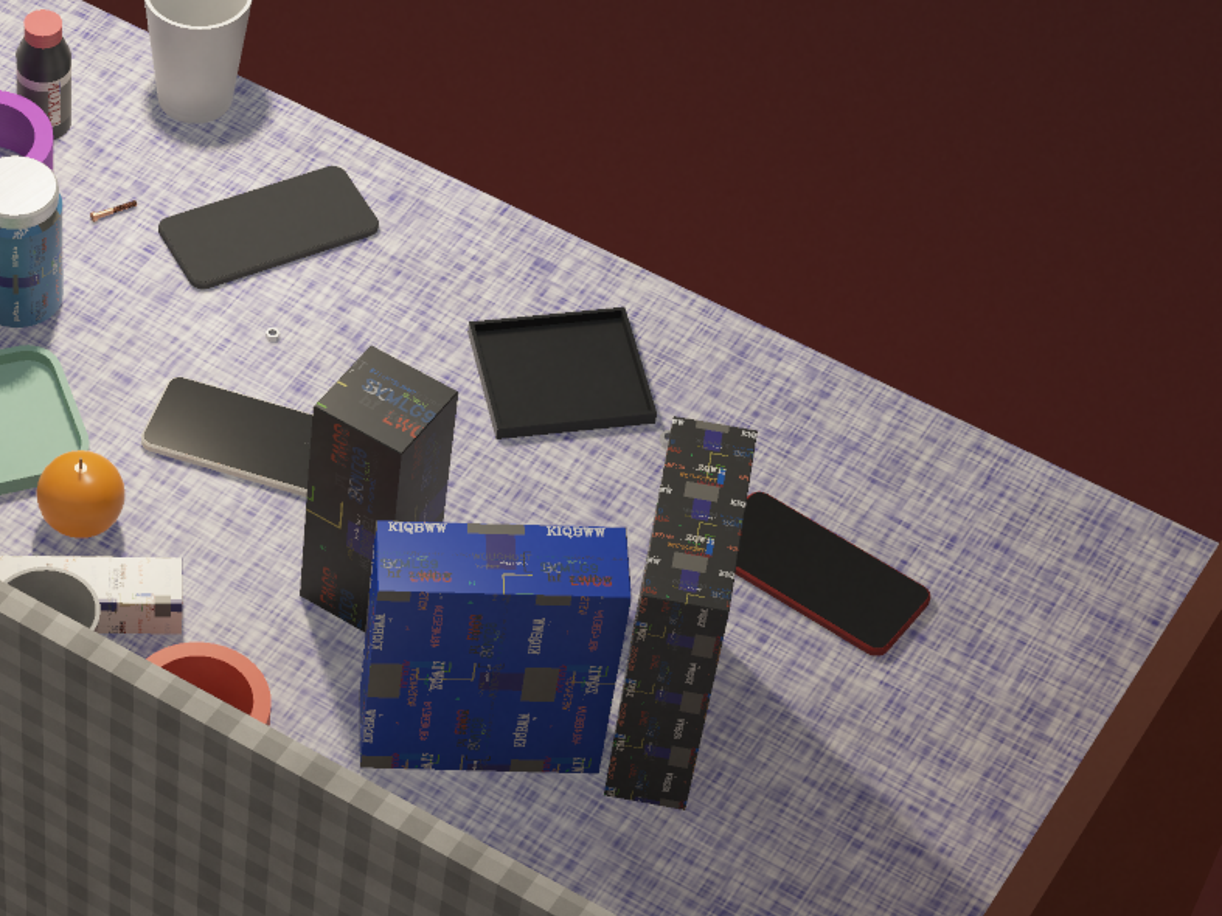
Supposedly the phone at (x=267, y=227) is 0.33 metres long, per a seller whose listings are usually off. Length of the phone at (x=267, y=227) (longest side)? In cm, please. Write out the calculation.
Distance from the camera ≈ 282.7 cm
Edge pixels: (174, 257), (361, 197)
Size in pixels = √((361 - 174)² + (257 - 197)²) = 196 px
Focal length ≈ 3640 px
True size = distance from the camera · size in pixels / focal length = 282.7 · 196 / 3640 = 15.2 cm
